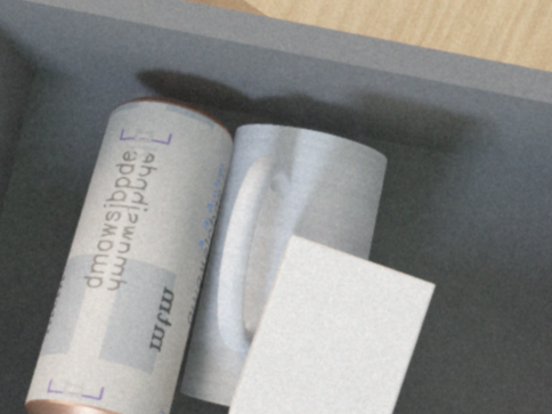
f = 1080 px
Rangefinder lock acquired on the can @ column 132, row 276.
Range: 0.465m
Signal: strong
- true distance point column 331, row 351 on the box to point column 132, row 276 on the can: 0.104m
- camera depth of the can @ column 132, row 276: 0.465m
